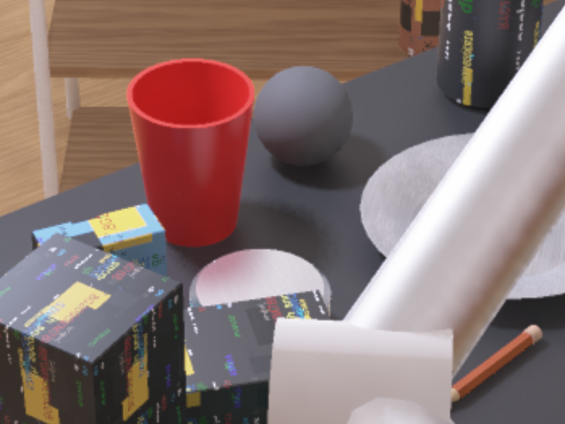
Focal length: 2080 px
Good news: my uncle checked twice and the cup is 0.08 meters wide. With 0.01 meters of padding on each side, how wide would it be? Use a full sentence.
That would be 0.1 meters.
